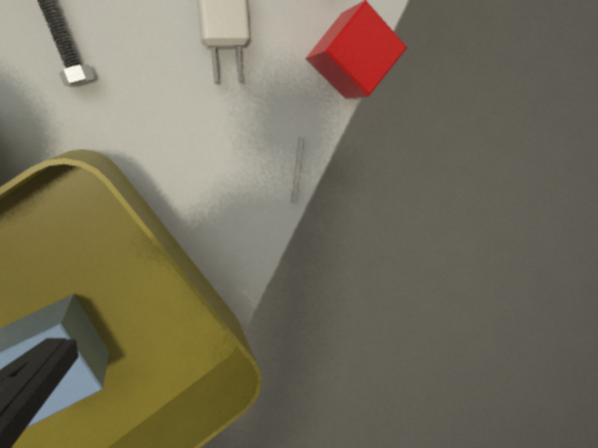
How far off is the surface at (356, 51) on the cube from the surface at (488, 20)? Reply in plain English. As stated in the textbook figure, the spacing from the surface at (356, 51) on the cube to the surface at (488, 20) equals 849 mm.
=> The straight-line distance between the surface at (356, 51) on the cube and the surface at (488, 20) is 849 mm.
